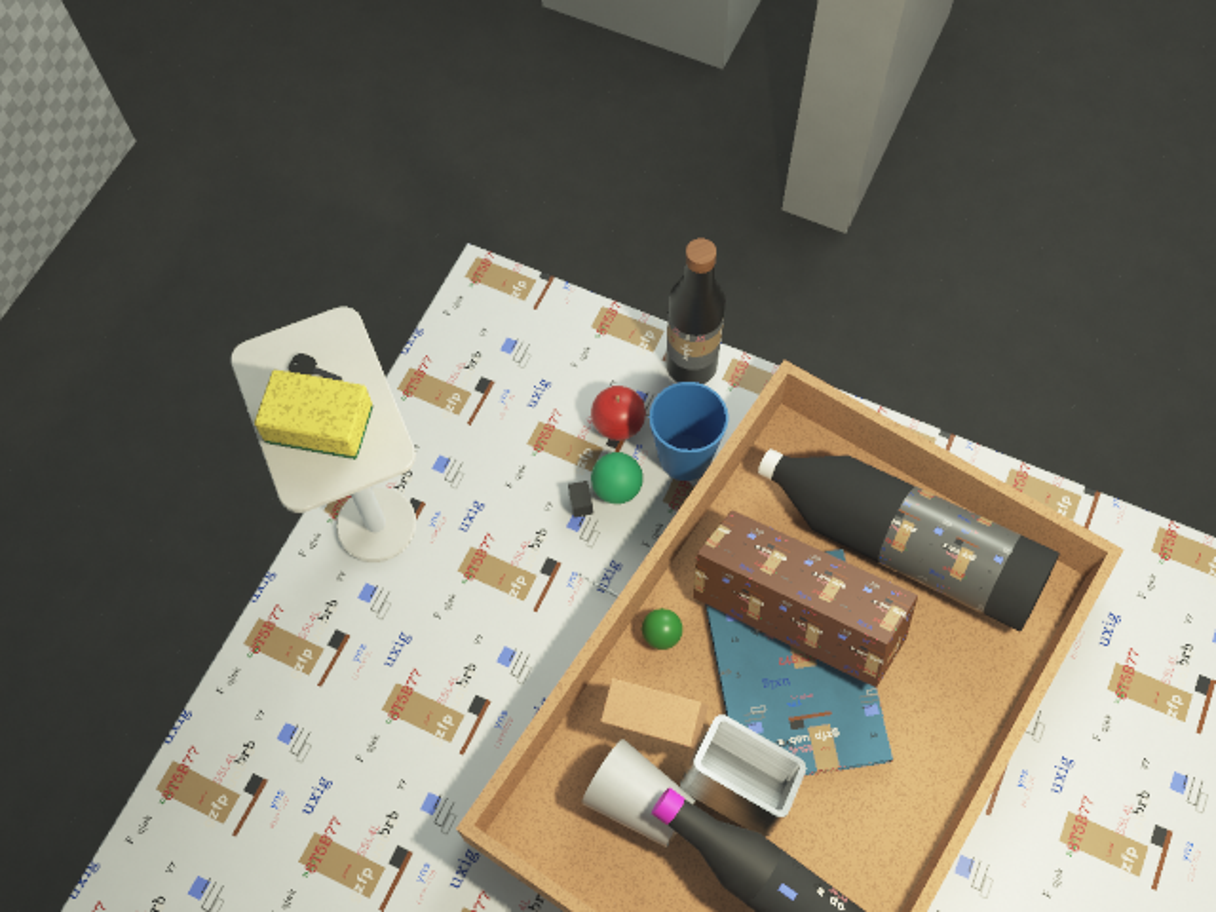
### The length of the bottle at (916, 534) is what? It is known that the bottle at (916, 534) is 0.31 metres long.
0.31 metres

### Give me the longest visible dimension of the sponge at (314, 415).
0.092 metres

